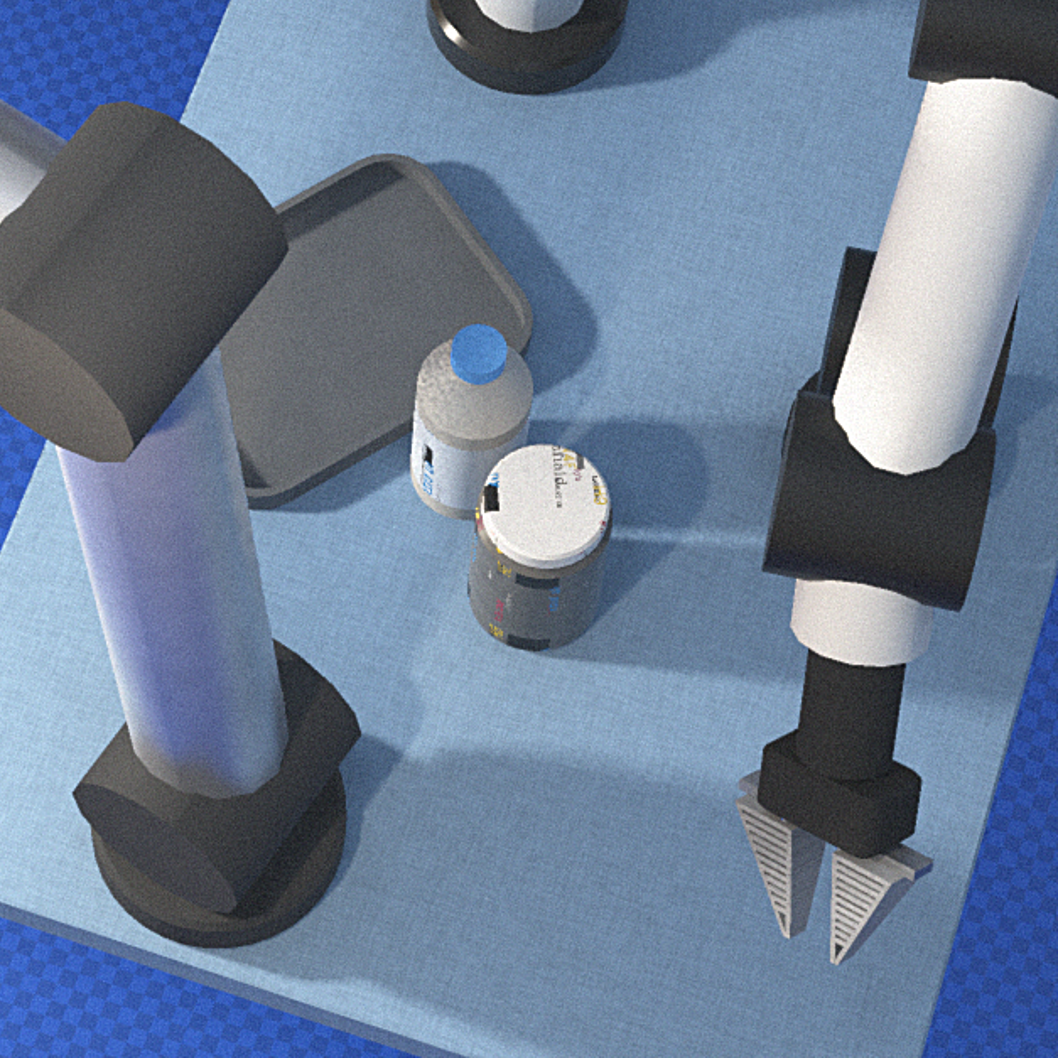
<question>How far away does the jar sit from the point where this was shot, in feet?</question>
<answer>7.3ft</answer>
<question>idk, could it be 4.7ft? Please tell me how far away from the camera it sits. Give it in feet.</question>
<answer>7.3ft</answer>
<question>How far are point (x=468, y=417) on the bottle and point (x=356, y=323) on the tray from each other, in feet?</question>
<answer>0.6ft</answer>
